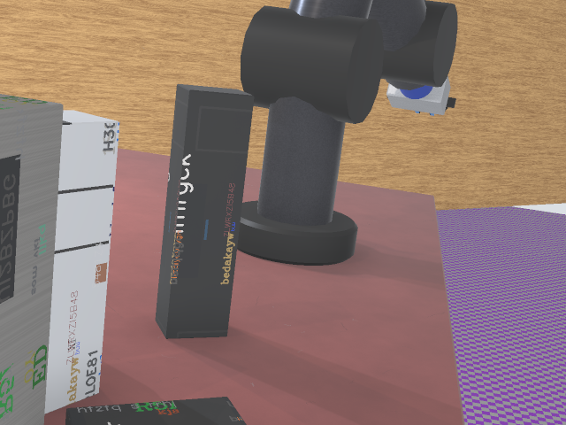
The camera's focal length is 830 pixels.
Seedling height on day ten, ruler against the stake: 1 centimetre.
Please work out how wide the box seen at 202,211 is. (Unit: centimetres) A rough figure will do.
5
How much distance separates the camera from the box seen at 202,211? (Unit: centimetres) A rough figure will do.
59
